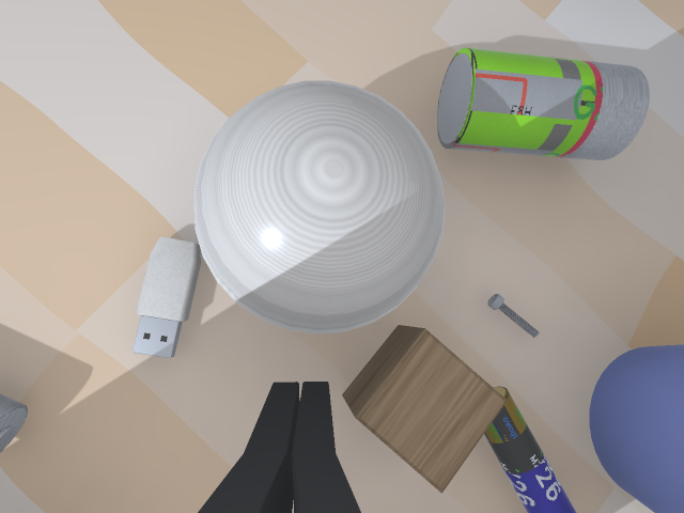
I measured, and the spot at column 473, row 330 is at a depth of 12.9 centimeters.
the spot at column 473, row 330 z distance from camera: 12.9 centimeters.
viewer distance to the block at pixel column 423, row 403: 9.6 centimeters.
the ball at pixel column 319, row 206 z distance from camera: 6.8 centimeters.
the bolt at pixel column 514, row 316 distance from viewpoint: 12.7 centimeters.
